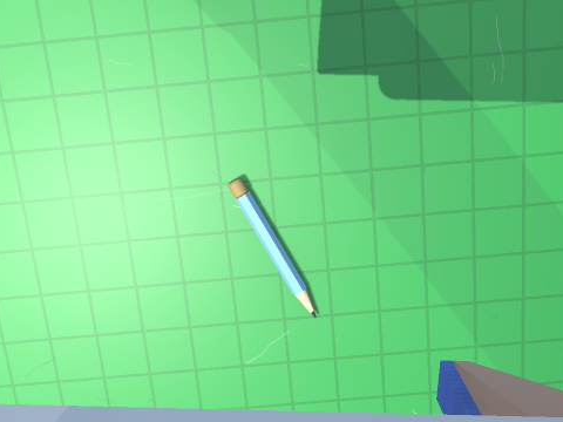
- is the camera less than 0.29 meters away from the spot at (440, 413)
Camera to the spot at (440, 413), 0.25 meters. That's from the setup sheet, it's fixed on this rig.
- Yep
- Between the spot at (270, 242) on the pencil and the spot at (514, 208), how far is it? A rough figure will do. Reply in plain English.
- As the crow flies, the spot at (270, 242) on the pencil to the spot at (514, 208) is 0.1 meters.
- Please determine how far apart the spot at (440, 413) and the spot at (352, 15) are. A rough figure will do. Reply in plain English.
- As the crow flies, the spot at (440, 413) to the spot at (352, 15) is 0.17 meters.
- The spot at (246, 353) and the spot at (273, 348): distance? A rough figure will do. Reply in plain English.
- Taking depth into account, the spot at (246, 353) and the spot at (273, 348) are 0.01 meters apart.
